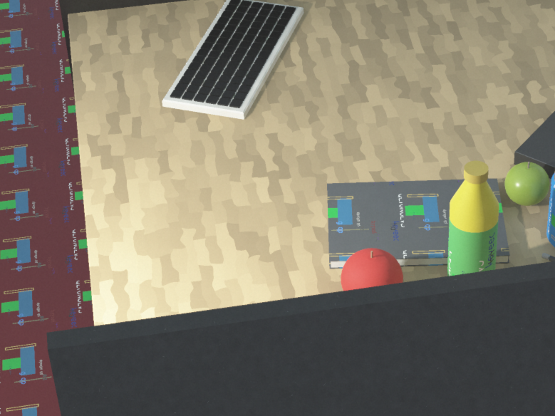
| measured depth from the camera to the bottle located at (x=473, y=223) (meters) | 1.87 |
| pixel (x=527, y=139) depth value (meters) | 2.16 |
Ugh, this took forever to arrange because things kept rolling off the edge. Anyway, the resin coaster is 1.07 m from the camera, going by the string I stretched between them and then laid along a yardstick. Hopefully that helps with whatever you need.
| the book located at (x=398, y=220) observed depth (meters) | 2.06 |
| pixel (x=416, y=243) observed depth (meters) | 2.02 |
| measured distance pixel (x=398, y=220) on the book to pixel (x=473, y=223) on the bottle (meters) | 0.2 |
